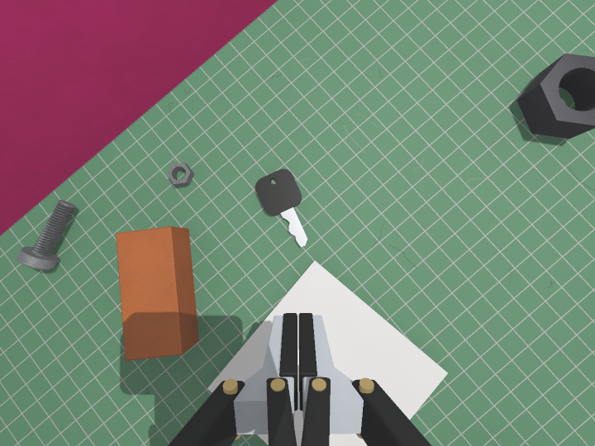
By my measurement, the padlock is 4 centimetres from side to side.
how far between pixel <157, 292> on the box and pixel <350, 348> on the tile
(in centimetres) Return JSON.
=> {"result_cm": 11.4}
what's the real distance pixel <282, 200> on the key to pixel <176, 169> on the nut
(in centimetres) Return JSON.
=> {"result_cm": 7}
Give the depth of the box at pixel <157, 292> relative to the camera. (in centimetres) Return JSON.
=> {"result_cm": 17.1}
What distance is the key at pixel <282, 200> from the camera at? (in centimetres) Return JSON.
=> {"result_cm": 19.4}
